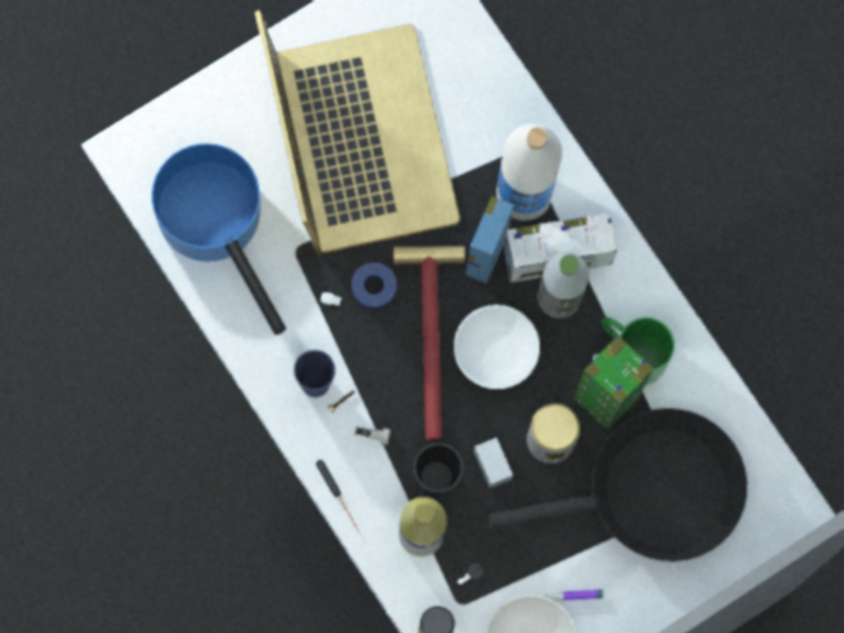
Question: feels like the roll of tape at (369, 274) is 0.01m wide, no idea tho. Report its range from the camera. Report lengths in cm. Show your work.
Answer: Physical size: about 6.9 cm
Edge pixels: (352, 286), (396, 286)
Size in the image = 396 - 352 = 44 px
Focal length: about 2850 px
Depth = focal length * physical size / size in the image = 2850 * 6.9 / 44 = 446.9 cm
